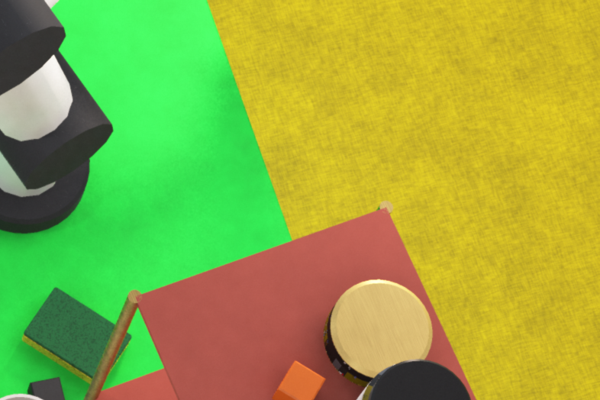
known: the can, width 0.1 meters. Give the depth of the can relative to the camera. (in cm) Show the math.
Physical size ≈ 10.0 cm (your figure)
Edge pixels: (326, 352), (423, 305)
Size in the image = √((423 - 326)² + (352 - 305)²) = 108 px
Focal length ≈ 2460 px
Distance from the camera = focal length · physical size / size in the image = 2460 · 10.0 / 108 = 227.8 cm
